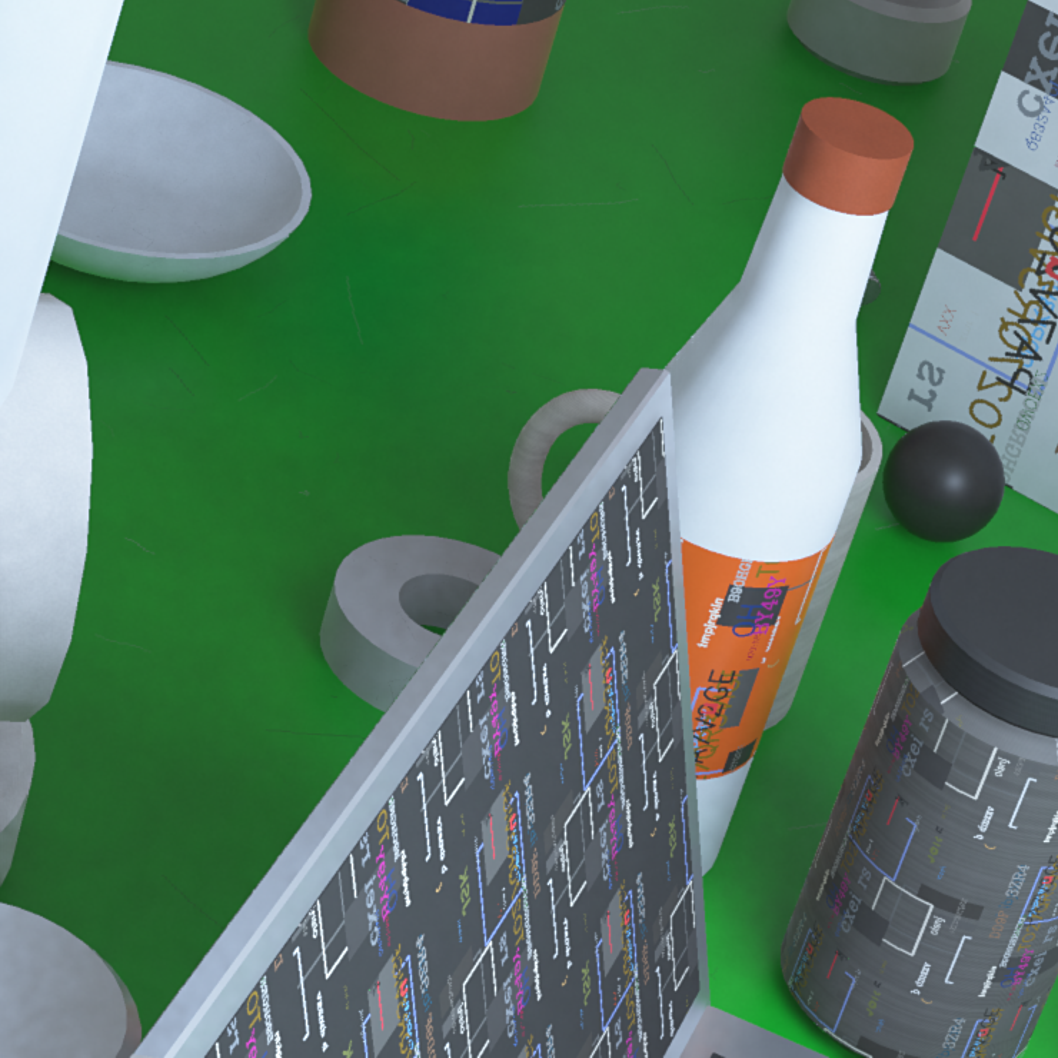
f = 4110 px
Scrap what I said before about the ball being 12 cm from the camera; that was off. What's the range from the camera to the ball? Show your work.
Real size ≈ 3.9 cm
Edges: (900, 524), (985, 439)
Size in the image = √((985 − 900)² + (524 − 439)²) = 120 px
Distance = focal length × real size / size in the image = 4110 × 3.9 / 120 = 133.6 cm
